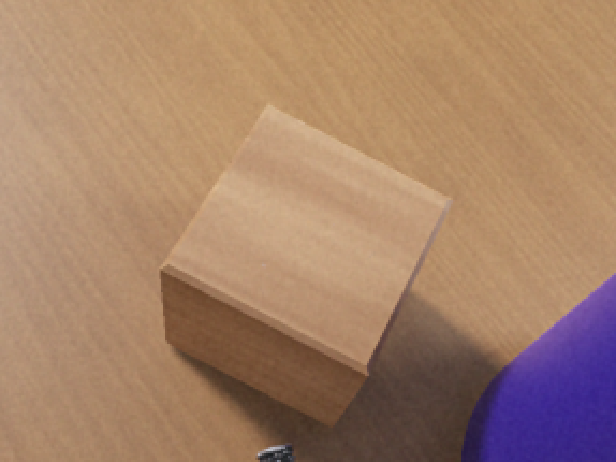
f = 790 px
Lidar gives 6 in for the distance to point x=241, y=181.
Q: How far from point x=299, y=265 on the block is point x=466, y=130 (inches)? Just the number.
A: 4
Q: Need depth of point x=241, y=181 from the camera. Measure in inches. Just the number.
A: 6
